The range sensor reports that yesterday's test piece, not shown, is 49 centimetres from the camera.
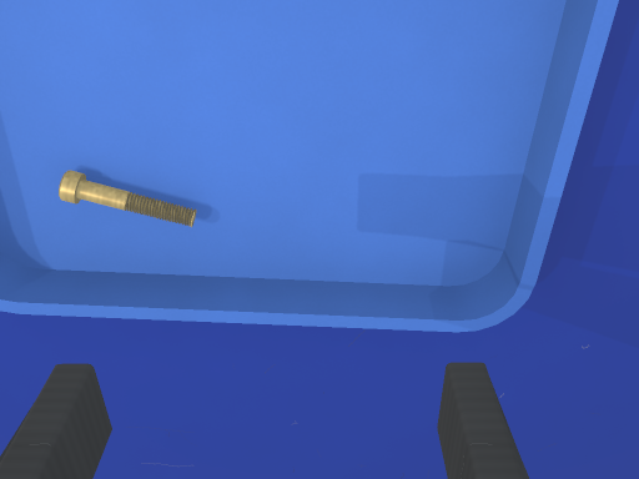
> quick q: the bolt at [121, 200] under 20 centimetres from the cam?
yes
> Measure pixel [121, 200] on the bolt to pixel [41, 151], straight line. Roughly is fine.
about 3 centimetres
